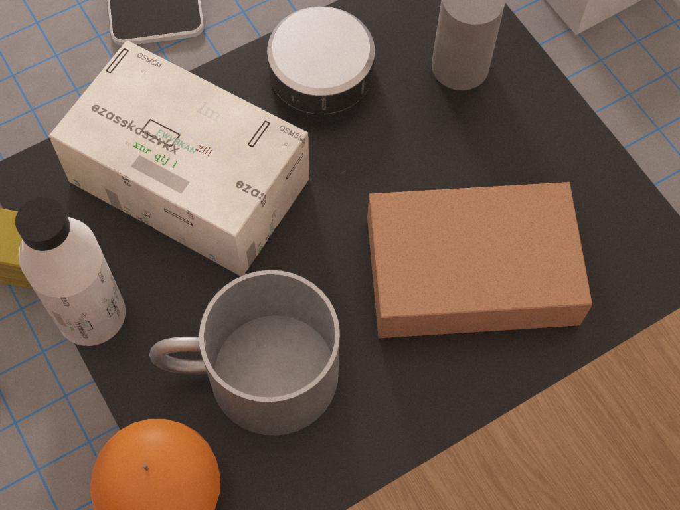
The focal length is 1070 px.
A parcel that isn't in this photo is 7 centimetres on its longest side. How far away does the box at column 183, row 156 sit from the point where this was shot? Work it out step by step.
Real size ≈ 17.2 cm
Opposite edges: (80, 97), (286, 211)
Apparent size = √((286 − 80)² + (211 − 97)²) = 235 px
Distance = focal length × real size / apparent size = 1070 × 17.2 / 235 = 78.3 cm
